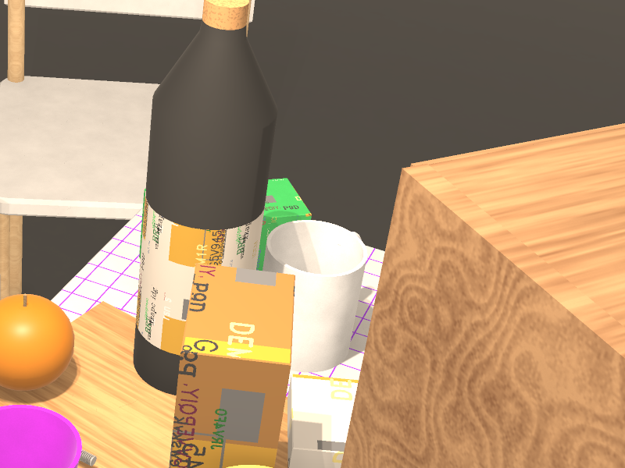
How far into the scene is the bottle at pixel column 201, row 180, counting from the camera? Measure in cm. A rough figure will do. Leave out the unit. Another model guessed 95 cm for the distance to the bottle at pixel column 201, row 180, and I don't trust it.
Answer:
83
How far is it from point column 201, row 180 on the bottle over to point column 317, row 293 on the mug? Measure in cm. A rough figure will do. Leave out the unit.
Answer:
16
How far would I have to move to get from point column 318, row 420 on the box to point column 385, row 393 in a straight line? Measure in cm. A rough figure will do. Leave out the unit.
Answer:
16
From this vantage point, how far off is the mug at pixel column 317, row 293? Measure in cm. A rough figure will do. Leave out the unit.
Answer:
94
